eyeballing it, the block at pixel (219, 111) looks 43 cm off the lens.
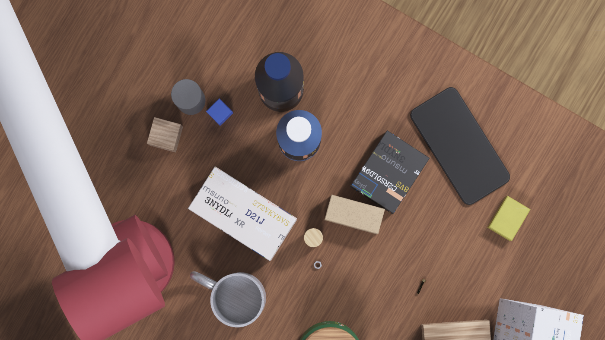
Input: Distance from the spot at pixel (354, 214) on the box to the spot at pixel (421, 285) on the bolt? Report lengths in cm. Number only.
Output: 13
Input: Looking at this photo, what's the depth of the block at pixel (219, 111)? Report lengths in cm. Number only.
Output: 179
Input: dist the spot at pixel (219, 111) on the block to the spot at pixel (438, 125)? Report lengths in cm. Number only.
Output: 29
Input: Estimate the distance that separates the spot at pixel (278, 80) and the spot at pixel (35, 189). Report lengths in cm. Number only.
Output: 31
